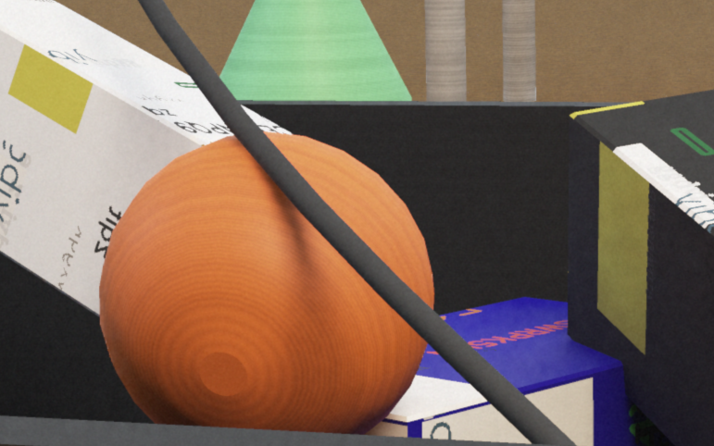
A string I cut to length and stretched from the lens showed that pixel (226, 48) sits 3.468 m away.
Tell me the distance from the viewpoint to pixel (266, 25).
0.821 m.
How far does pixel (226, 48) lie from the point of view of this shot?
According to the information above, 3.468 m.
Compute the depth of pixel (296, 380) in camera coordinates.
That's 0.5 m.
